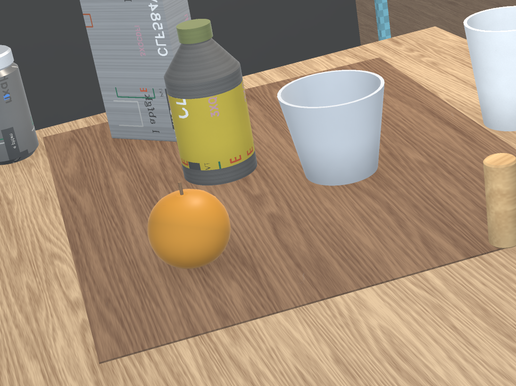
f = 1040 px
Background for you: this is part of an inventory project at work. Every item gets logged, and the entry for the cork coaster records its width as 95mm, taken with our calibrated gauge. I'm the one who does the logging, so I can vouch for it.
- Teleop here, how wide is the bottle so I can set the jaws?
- 67mm
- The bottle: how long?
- 145mm
